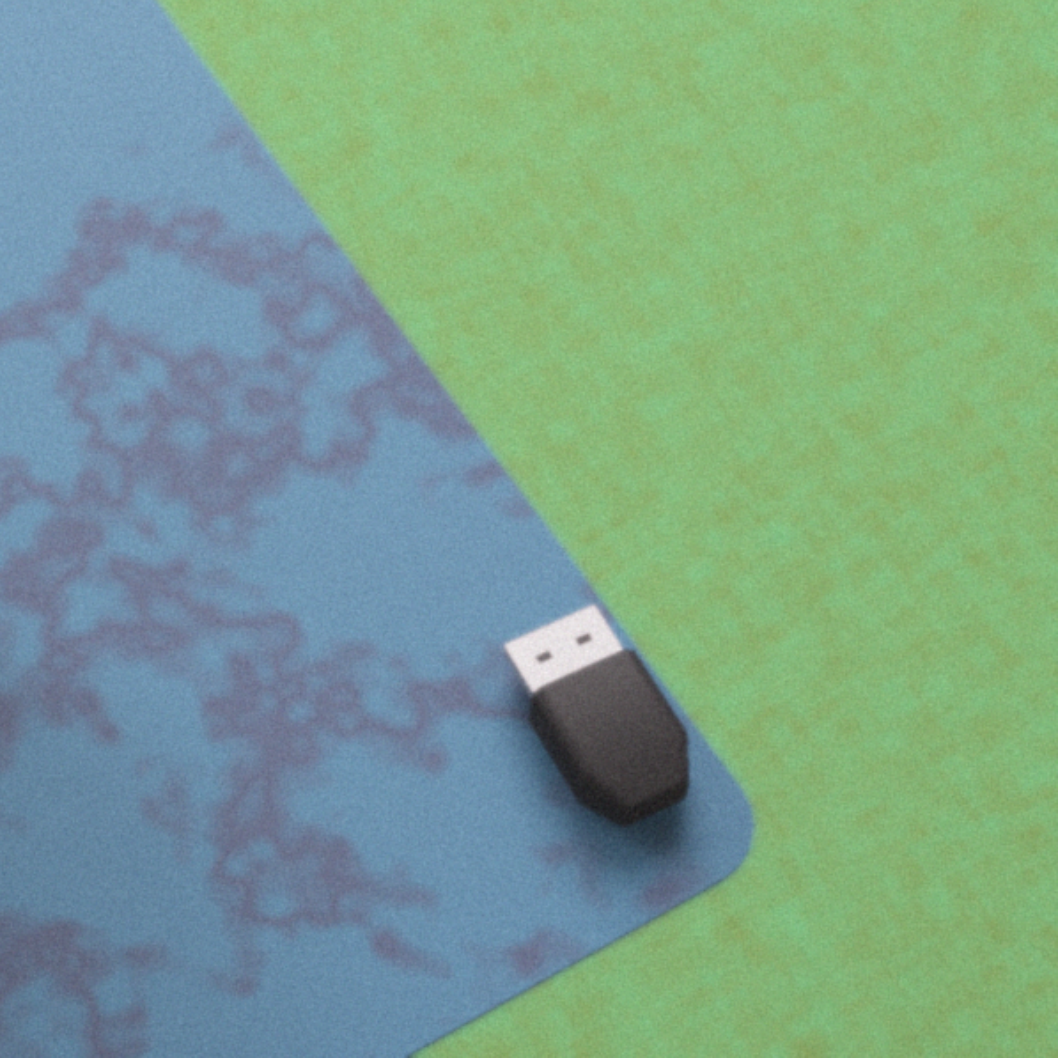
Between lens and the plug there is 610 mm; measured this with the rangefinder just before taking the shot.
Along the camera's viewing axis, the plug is 610 mm out.
